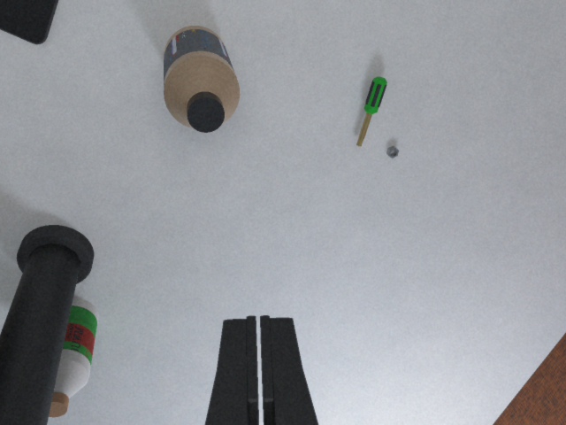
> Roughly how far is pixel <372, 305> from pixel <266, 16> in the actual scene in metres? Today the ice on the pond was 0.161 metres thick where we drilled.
0.482
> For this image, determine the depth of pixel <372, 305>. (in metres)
0.779
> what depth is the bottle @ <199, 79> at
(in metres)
0.387
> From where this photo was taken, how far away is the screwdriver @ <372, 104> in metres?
0.556
